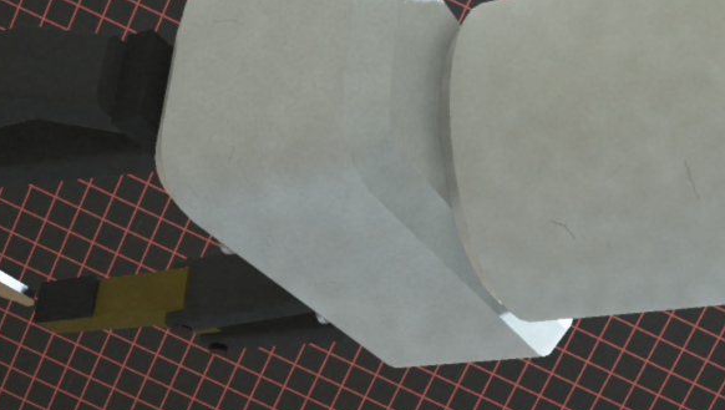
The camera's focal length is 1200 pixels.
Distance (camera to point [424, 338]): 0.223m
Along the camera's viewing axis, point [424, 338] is 0.223m out.
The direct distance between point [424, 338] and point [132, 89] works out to 0.073m.
